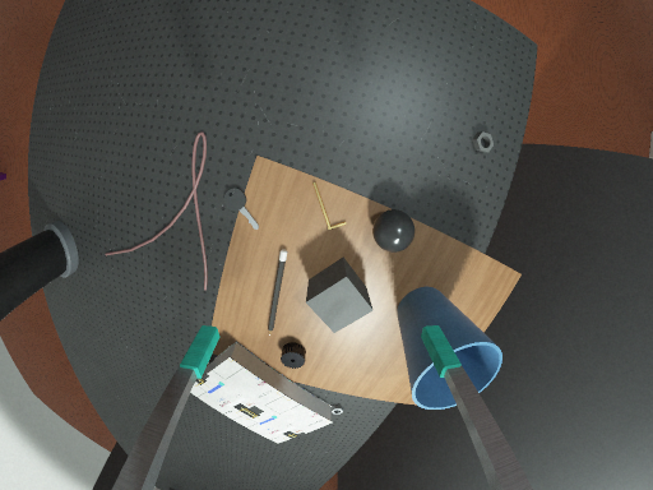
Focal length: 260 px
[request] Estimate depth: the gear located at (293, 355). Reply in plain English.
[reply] The gear located at (293, 355) is at a depth of 286 mm.
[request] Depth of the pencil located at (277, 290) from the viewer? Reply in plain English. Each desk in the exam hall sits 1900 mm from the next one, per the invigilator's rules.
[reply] The camera is separated from the pencil located at (277, 290) by 268 mm.
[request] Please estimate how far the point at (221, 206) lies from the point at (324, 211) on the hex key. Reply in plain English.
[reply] The 3D distance between the point at (324, 211) on the hex key and the point at (221, 206) comes to 105 mm.
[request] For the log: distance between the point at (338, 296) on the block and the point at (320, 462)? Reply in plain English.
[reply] As the crow flies, the point at (338, 296) on the block to the point at (320, 462) is 491 mm.
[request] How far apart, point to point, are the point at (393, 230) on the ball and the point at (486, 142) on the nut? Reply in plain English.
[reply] The vector from the point at (393, 230) on the ball to the point at (486, 142) on the nut has a length of 145 mm.
